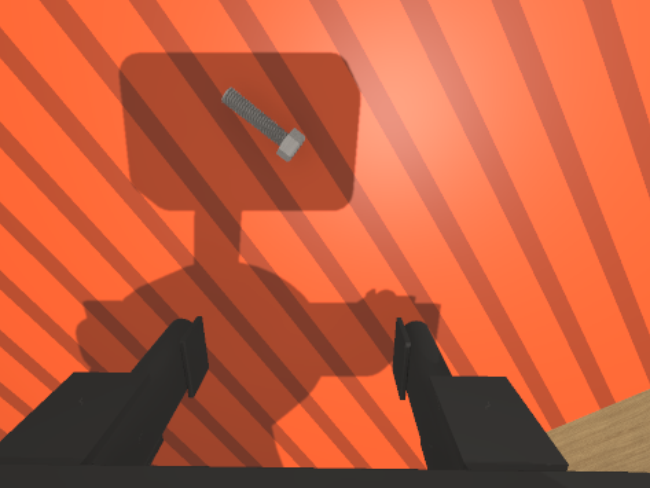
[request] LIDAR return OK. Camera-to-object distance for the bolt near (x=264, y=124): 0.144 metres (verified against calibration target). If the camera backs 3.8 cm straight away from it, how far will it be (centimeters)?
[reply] 18.2
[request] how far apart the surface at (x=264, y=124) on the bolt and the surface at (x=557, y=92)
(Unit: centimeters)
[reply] 13.5
